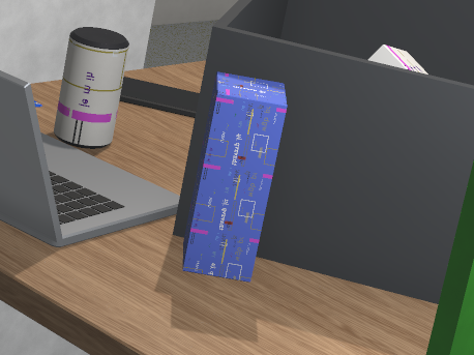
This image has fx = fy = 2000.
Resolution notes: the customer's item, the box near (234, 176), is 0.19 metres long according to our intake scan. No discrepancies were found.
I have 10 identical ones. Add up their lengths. Going by the figure you gave, it's 1.9 metres.
